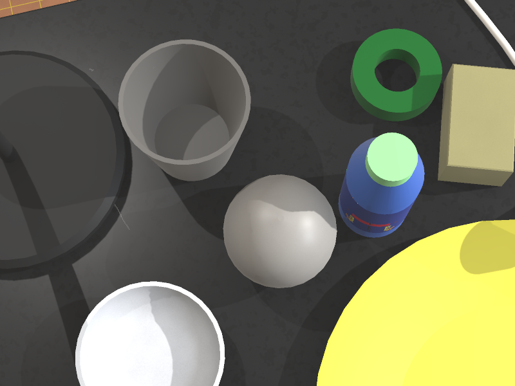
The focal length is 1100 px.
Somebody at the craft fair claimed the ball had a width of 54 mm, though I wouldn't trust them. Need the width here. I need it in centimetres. approximately 7.2 cm
